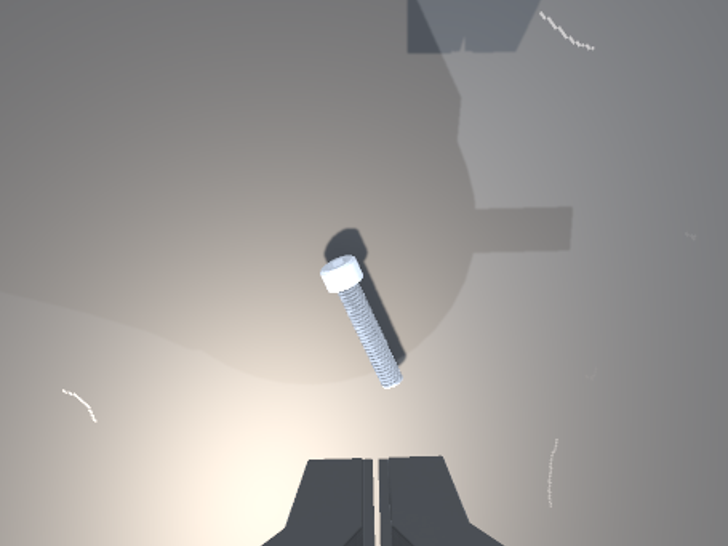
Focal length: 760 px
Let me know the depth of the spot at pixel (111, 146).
17.9 centimetres
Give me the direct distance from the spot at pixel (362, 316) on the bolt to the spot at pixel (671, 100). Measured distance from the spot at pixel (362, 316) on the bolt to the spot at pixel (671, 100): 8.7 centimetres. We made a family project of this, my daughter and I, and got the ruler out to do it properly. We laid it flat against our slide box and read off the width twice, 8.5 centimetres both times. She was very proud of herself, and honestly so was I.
8.7 centimetres
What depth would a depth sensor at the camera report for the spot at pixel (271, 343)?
19.5 centimetres
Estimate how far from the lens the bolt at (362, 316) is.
18.4 centimetres
